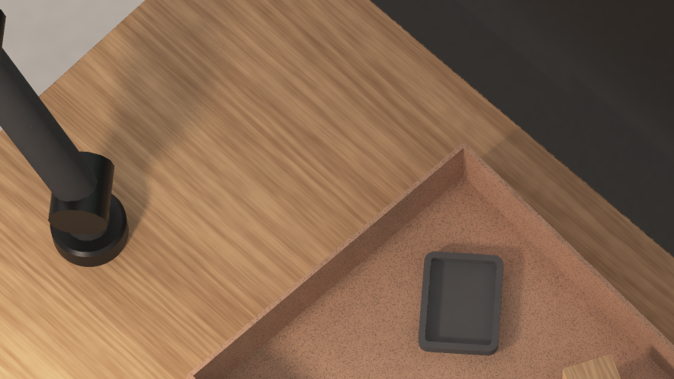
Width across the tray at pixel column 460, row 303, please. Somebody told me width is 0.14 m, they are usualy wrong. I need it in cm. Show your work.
Depth ≈ 380.6 cm
Opposite edges: (421, 300), (500, 306)
Size in the image = √((500 - 421)² + (306 - 300)²) = 79 px
Focal length ≈ 3530 px
True size = depth · size in the image / focal length = 380.6 · 79 / 3530 = 8.5 cm
